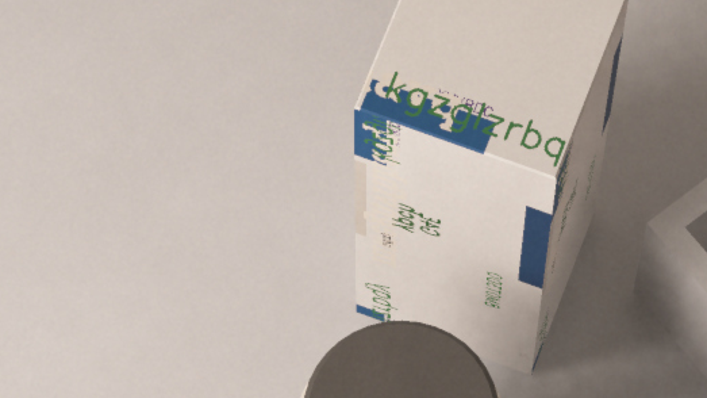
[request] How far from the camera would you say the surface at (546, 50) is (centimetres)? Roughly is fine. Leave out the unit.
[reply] 123
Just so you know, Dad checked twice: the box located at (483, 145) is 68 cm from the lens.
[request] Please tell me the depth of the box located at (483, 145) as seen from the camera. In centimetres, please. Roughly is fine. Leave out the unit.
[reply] 68
